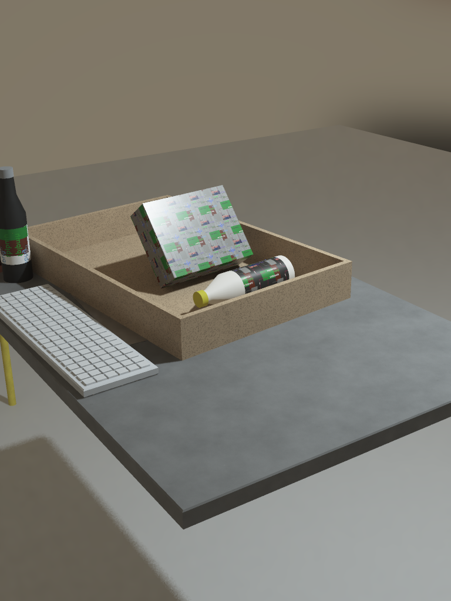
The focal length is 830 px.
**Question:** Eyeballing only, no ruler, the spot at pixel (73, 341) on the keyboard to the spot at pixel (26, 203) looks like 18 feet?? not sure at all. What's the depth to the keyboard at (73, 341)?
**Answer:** Around 4.6 feet

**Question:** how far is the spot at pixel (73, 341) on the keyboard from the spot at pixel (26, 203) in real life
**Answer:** Around 14.2 feet

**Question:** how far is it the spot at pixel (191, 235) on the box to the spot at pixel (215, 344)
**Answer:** Around 1.1 feet

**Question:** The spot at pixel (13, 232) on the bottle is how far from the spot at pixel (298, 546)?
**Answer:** Around 4.1 feet

